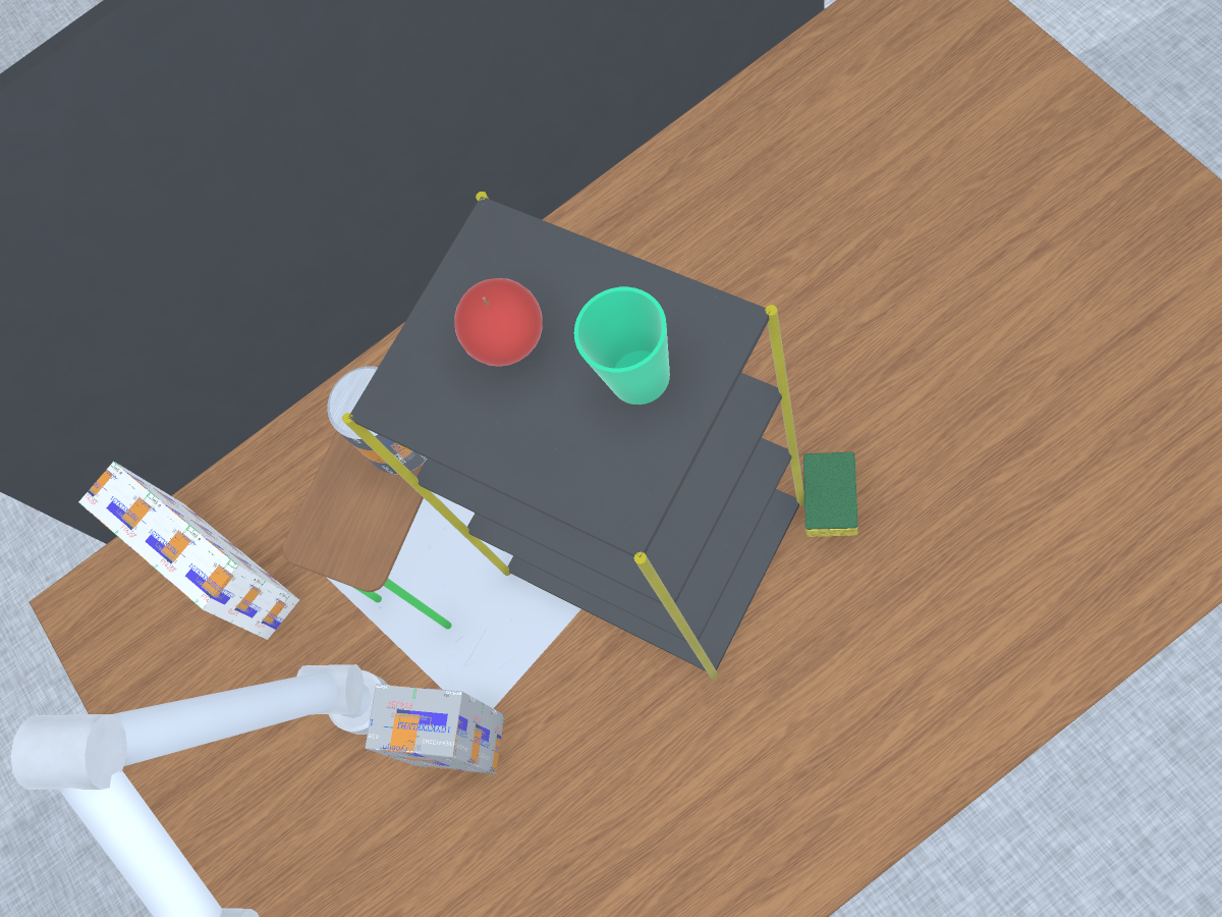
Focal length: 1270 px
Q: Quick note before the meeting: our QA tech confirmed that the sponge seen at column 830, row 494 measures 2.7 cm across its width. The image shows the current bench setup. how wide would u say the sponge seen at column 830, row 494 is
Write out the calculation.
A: Physical size: about 2.7 cm (as stated)
So the width is 2.7 cm.
